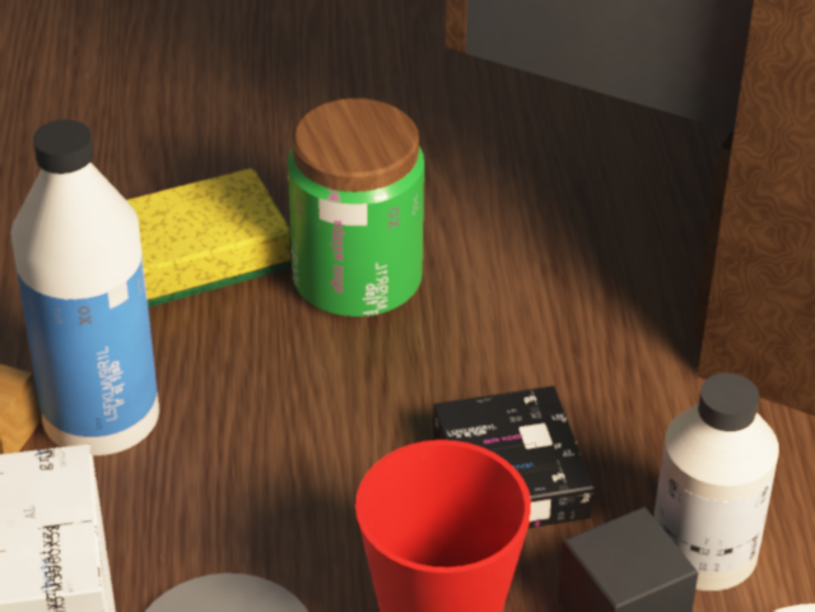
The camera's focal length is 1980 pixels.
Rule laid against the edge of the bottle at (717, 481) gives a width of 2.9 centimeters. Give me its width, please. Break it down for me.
Physical span ≈ 2.9 cm (your figure)
Answer: 2.9 cm
